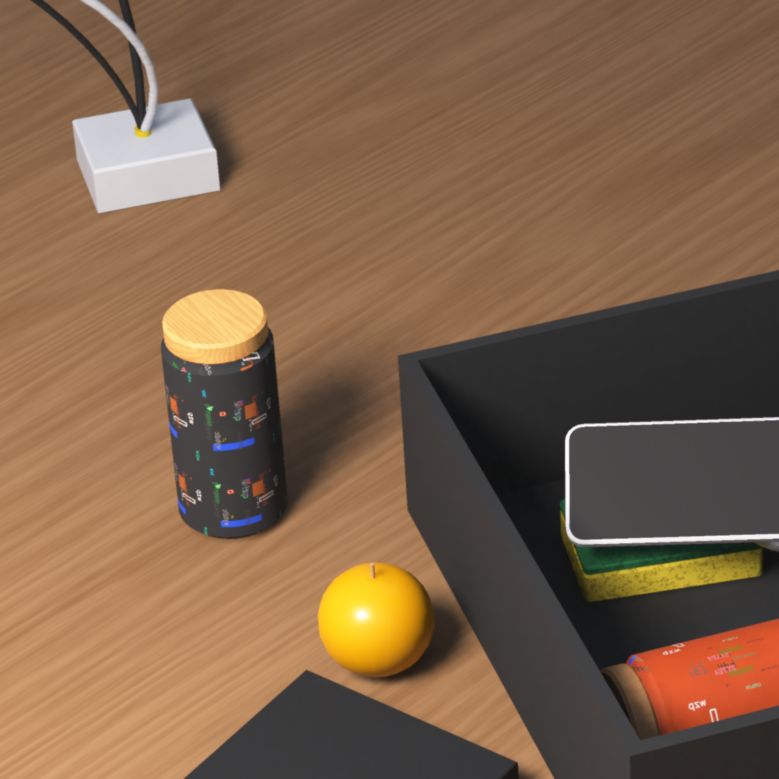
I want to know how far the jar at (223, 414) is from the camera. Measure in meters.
2.09 meters
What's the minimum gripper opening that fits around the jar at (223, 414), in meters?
0.07 meters
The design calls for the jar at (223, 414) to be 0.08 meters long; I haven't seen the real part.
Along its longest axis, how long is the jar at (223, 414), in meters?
0.16 meters
